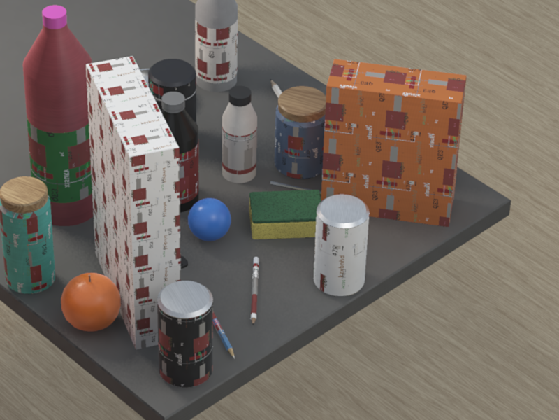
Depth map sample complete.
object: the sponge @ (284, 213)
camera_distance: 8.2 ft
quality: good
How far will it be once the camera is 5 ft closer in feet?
3.2 ft
